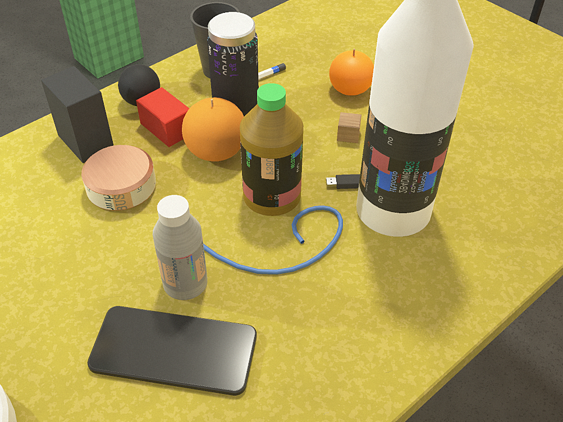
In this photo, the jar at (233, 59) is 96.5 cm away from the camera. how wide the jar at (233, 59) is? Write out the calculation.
Distance = 96.5 cm (your figure)
Edge pixels: (209, 65), (257, 63)
Apparent size = sqrt((257 - 209)**2 + (65 - 63)**2) = 48 px
Focal length ~ 680 px
Actual size = distance * apparent size / focal length = 96.5 * 48 / 680 = 6.8 cm
